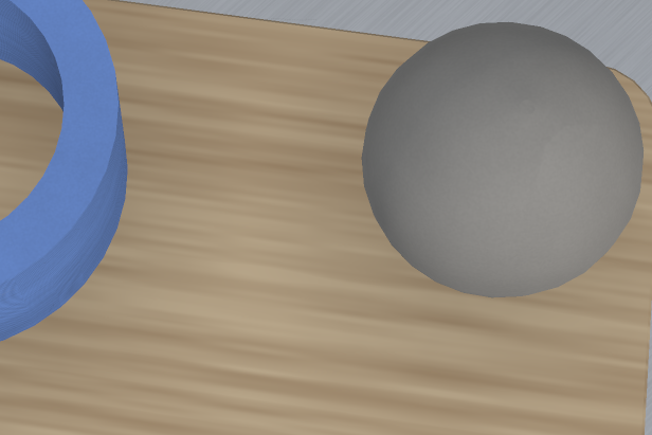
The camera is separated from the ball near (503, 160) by 366 mm.
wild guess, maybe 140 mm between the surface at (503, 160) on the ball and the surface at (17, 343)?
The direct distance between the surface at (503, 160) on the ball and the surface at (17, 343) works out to 141 mm.
